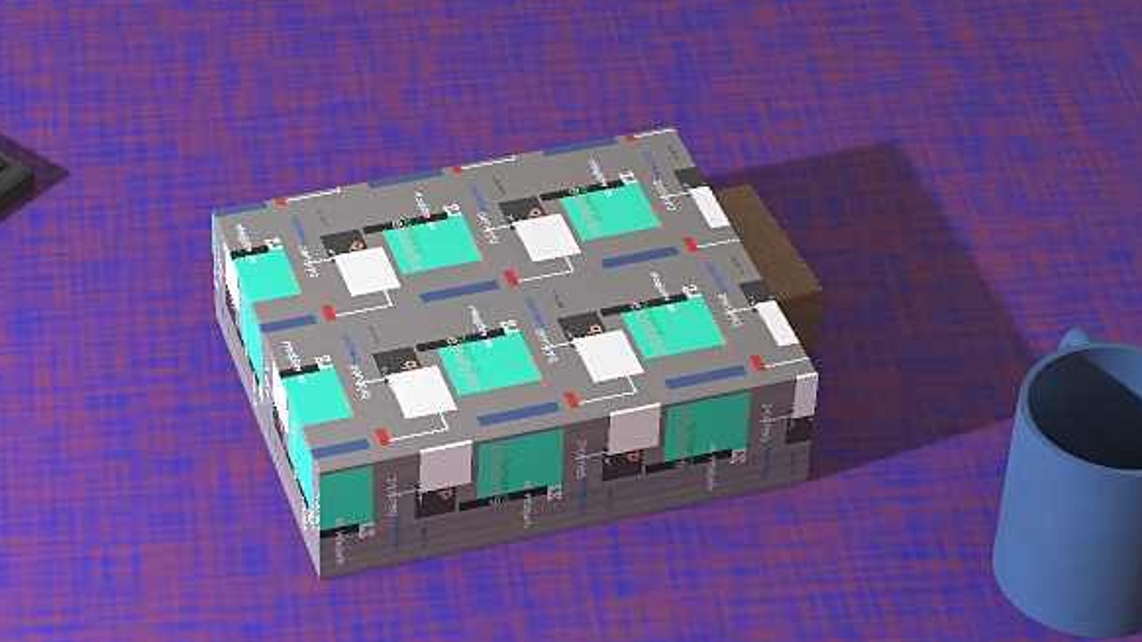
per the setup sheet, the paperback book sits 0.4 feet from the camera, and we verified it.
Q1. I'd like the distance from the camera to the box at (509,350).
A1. 4.6 feet.

